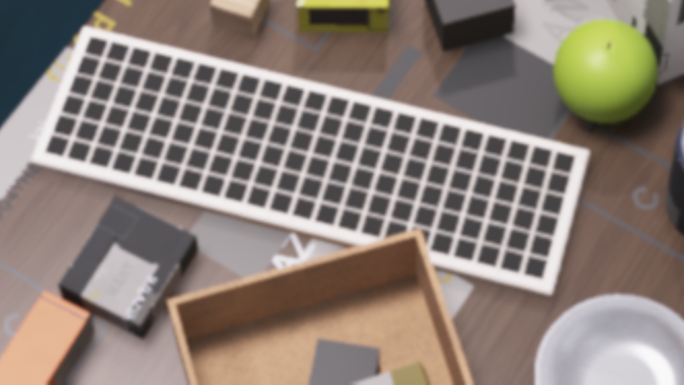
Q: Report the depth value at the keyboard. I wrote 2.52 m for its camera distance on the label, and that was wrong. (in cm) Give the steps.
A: Actual size ≈ 43.0 cm
Opposite edges: (57, 97), (569, 225)
Size in pixels = √((569 - 57)² + (225 - 97)²) = 528 px
Focal length ≈ 2450 px
Distance from the camera = focal length × actual size / size in pixels = 2450 × 43.0 / 528 = 199.5 cm
